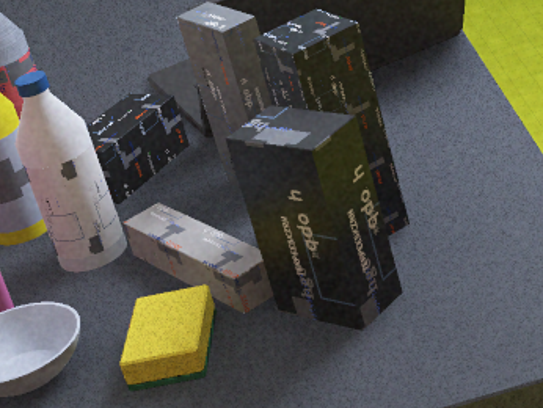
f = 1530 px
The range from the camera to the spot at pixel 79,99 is 1.91 metres.
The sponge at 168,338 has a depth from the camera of 1.3 metres.
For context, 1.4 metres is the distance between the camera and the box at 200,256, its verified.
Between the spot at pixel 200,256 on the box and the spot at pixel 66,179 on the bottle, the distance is 0.17 metres.
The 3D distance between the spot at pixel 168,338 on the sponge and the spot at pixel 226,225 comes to 0.24 metres.
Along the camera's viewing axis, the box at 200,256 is 1.4 metres out.
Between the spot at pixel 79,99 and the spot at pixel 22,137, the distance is 0.47 metres.
